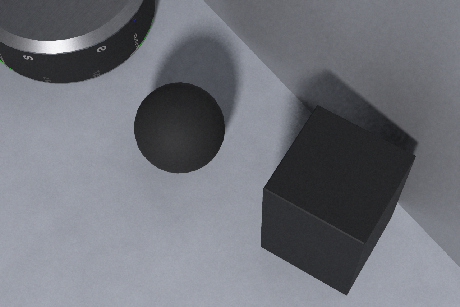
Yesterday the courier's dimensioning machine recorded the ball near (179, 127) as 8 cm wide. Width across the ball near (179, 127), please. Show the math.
Actual size ≈ 8.0 cm, as given
No estimate is needed, so the answer is 8.0 cm.
